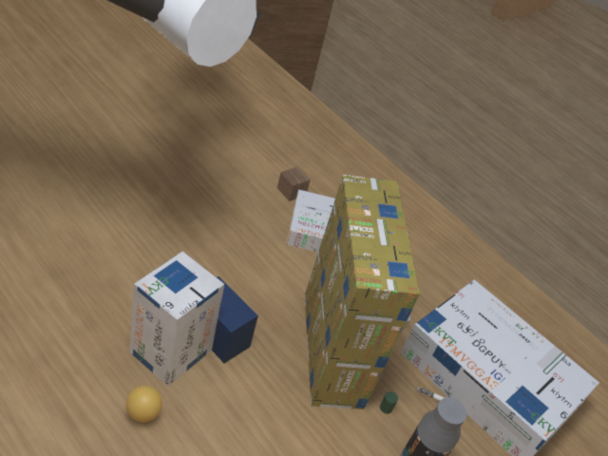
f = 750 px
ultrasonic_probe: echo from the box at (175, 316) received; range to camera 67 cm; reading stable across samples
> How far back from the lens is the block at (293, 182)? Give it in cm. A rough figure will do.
96
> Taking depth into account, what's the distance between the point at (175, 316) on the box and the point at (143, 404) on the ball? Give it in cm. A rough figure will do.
9
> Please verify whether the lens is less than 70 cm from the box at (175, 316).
yes
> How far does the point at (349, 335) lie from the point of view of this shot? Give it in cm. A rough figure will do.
68
